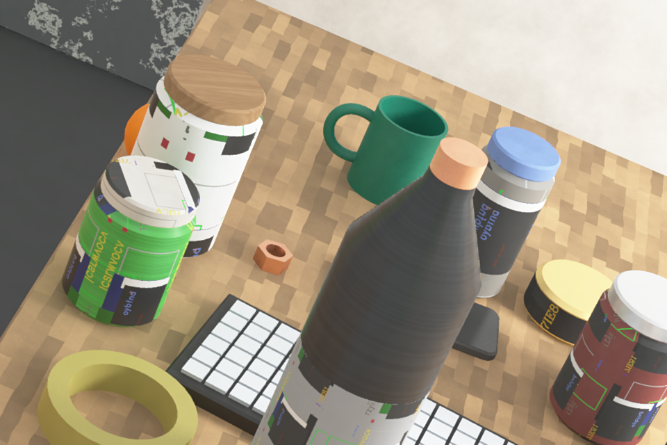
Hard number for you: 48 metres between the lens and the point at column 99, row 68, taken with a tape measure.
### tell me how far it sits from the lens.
It looks closer to 3.399 metres, so I'd double-check that 48 metres.

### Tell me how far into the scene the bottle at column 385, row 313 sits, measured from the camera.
~1.129 metres

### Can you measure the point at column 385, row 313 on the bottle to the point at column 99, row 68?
~2.335 metres

